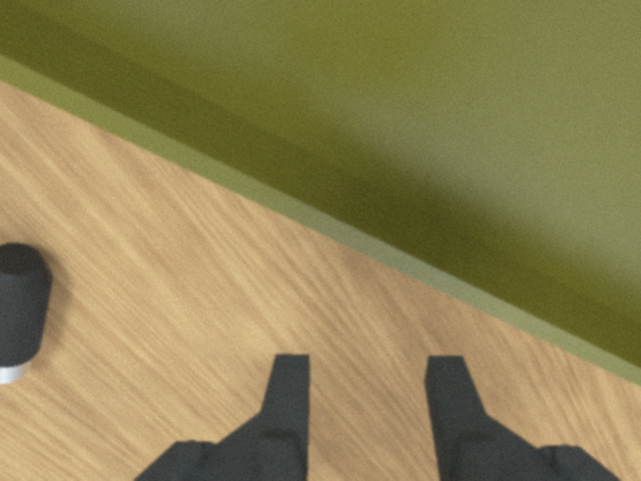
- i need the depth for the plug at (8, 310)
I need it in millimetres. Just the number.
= 181
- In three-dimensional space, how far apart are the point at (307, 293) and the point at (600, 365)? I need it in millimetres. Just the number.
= 91
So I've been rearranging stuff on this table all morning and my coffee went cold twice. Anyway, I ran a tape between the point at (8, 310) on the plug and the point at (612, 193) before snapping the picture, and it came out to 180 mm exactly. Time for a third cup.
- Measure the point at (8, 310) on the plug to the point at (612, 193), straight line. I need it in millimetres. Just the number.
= 180
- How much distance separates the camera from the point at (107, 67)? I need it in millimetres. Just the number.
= 145
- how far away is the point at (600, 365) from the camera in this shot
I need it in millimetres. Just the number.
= 179
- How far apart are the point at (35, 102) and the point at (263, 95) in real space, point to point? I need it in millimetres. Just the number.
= 63
